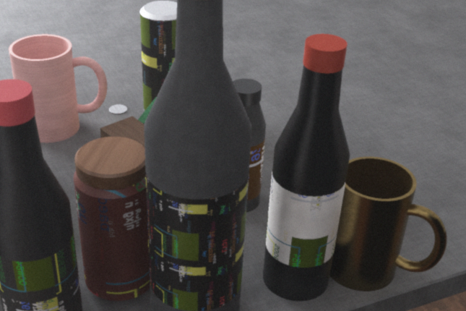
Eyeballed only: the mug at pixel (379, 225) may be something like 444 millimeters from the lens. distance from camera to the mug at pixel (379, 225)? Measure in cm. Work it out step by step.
Physical span ≈ 8.9 cm
Opposite edges: (339, 219), (446, 237)
Span in the image = √((446 - 339)² + (237 - 219)²) = 109 px
Focal length ≈ 700 px
Depth = focal length · physical span / span in the image = 700 · 8.9 / 109 = 57.2 cm
